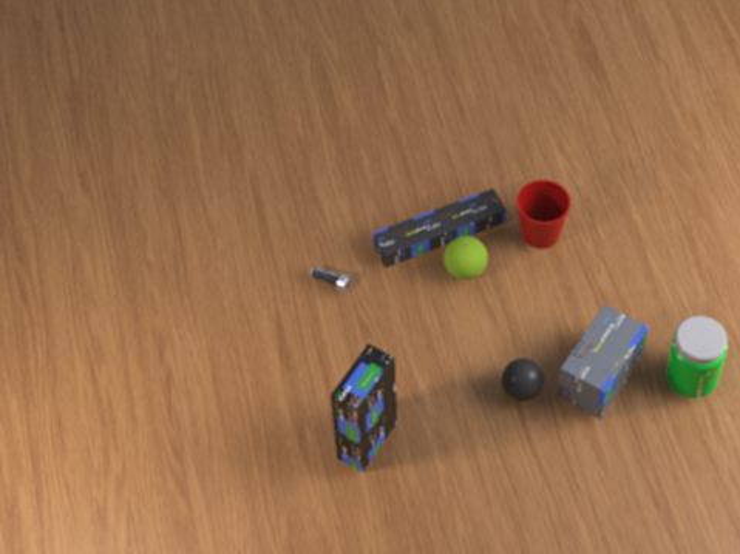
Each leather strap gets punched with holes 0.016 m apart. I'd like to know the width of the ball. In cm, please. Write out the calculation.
Depth ≈ 215.8 cm
Opposite edges: (502, 379), (543, 379)
Size in the image = 543 - 502 = 41 px
Focal length ≈ 1640 px
Physical size = depth · size in the image / focal length = 215.8 · 41 / 1640 = 5.4 cm
